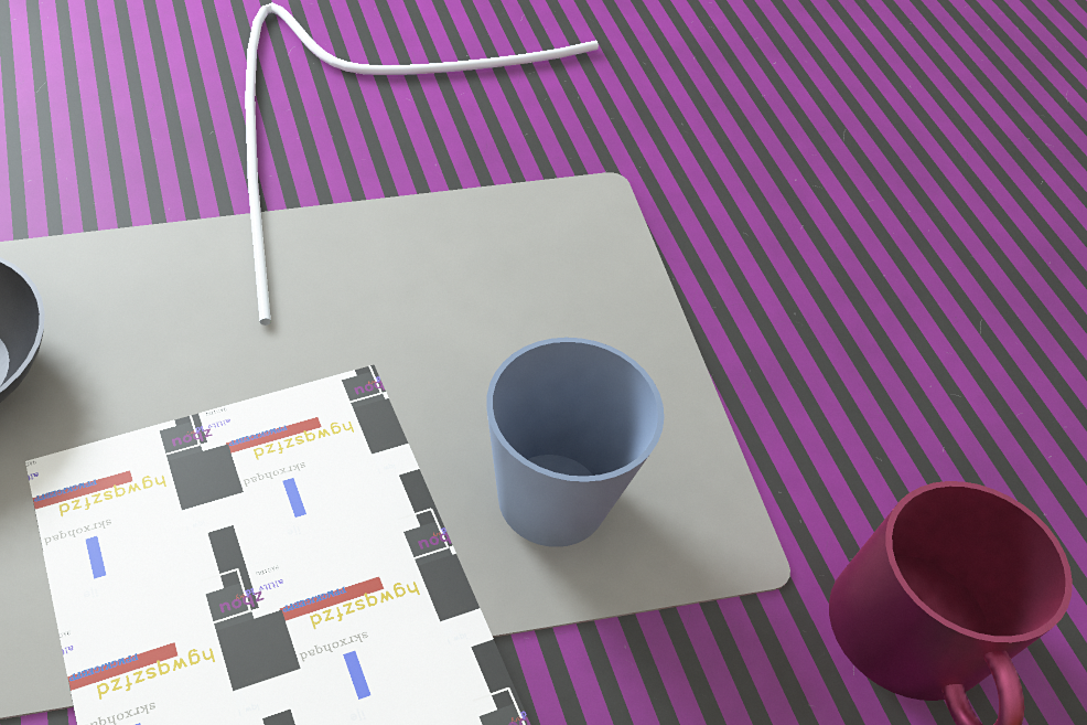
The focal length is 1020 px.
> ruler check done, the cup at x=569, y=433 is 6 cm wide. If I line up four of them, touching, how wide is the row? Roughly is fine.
That would be 24 cm.
